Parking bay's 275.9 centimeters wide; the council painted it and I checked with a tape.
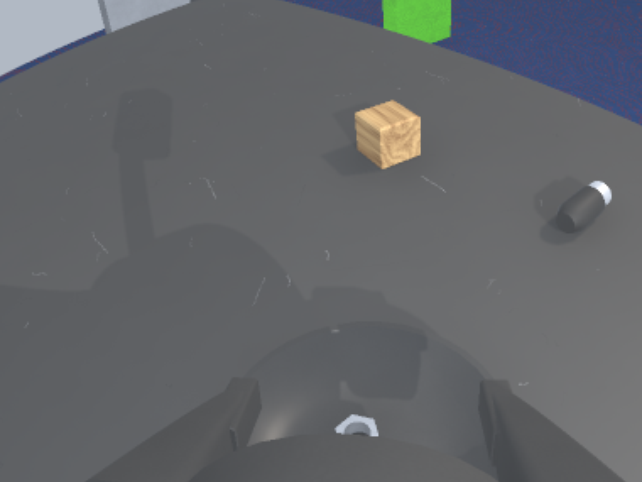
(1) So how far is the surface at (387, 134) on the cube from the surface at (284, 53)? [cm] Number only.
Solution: 25.2
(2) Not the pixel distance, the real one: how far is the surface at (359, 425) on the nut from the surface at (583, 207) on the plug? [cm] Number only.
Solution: 17.8
